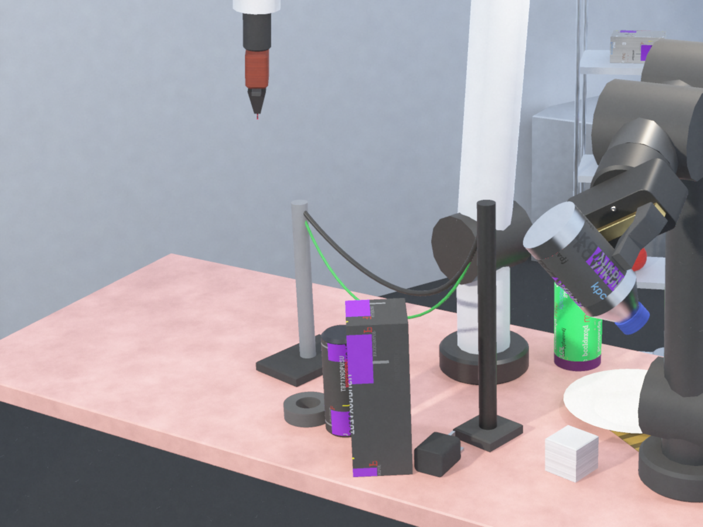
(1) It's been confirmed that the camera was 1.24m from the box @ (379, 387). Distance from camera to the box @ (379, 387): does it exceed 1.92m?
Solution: Nope.
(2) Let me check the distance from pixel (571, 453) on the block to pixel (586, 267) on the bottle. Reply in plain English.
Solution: Straight line: 0.33m.
